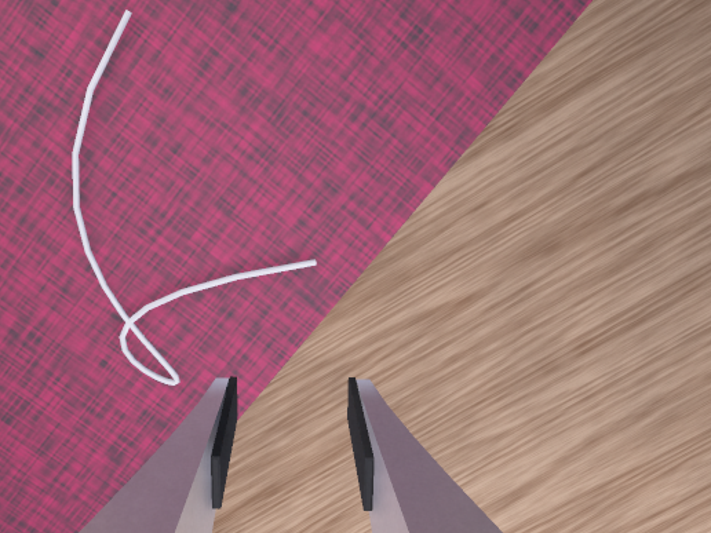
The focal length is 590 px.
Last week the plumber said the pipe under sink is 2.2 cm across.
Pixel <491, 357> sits 46 cm from the camera.
